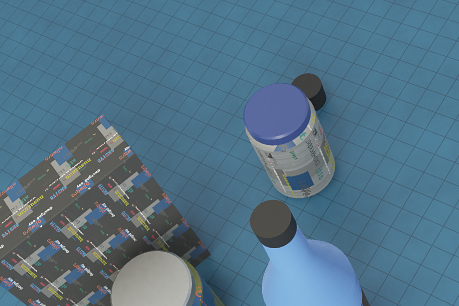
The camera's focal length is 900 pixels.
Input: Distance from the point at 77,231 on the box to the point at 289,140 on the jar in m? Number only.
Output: 0.224
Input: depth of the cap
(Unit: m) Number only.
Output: 1.018
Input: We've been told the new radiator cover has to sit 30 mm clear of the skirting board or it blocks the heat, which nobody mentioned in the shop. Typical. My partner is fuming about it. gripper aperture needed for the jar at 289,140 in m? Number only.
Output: 0.07
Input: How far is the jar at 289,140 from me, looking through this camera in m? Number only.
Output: 0.886
